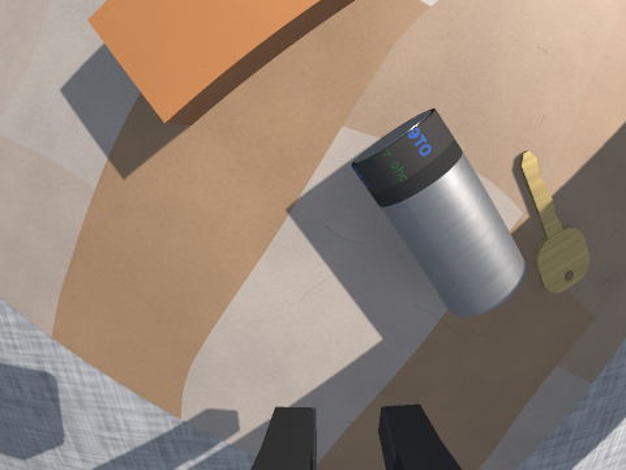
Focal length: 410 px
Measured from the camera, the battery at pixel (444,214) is 9 centimeters away.
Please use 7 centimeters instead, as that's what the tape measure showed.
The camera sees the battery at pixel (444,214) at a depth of 7 centimeters.
